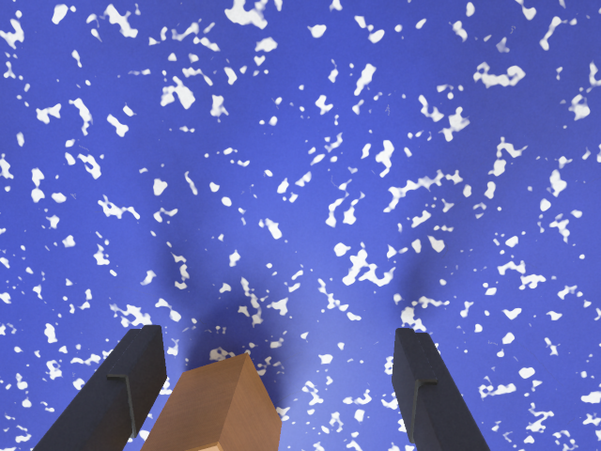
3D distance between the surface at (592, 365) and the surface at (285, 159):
14 cm
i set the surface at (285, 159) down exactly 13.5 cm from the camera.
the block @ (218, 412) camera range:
12.9 cm
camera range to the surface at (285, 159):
13.5 cm
